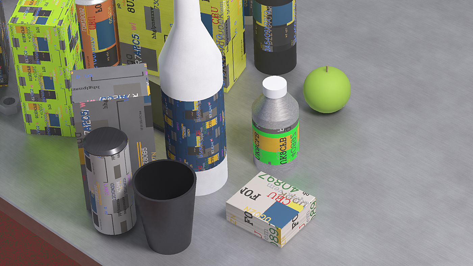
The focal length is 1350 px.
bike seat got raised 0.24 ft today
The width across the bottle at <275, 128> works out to 0.2 ft.
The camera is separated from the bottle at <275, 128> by 5.5 ft.
